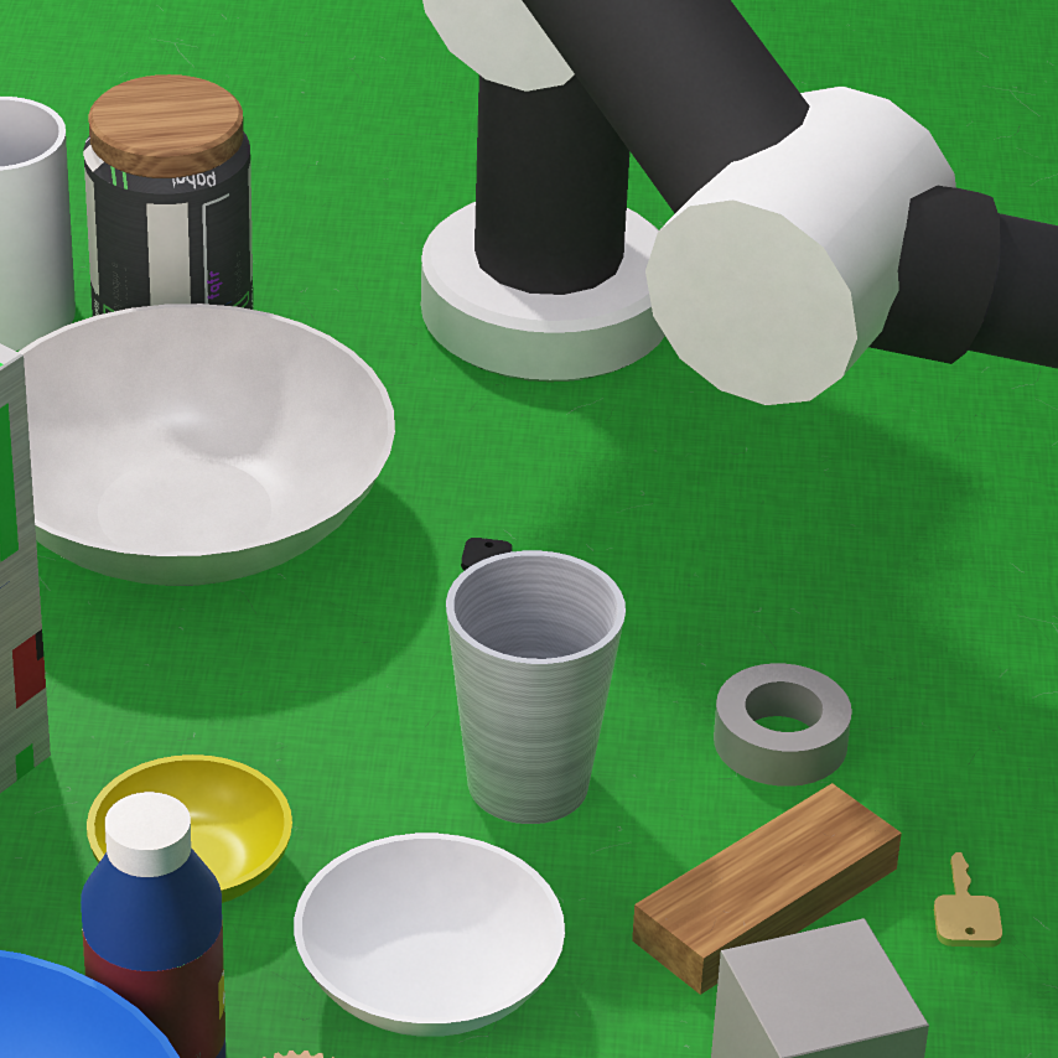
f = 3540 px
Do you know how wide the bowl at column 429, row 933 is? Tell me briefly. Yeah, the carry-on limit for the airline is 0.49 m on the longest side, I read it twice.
0.1 m or so.
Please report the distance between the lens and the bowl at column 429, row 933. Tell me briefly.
It's 1.37 m away.
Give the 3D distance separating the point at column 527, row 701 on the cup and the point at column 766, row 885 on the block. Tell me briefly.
That's roughly 0.12 m.
